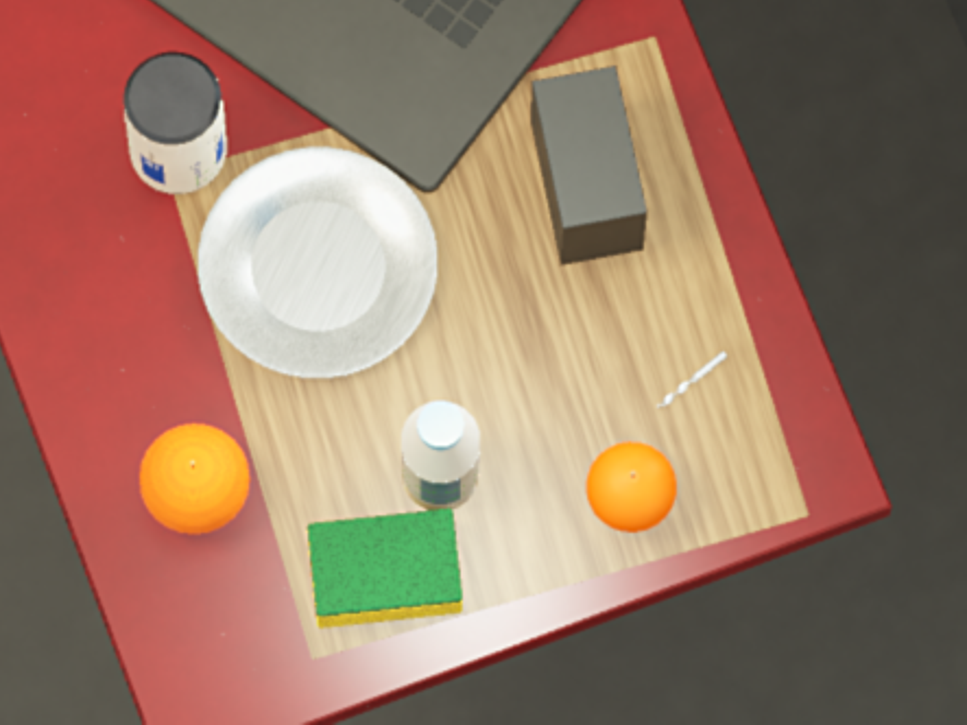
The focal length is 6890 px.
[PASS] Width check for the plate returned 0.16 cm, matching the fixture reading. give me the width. About 0.16 m, going by the photo. Is 0.16 cm a typo?
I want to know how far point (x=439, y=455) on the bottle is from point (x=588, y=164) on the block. Approximately 0.23 m.
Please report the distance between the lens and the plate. Approximately 4.72 m.
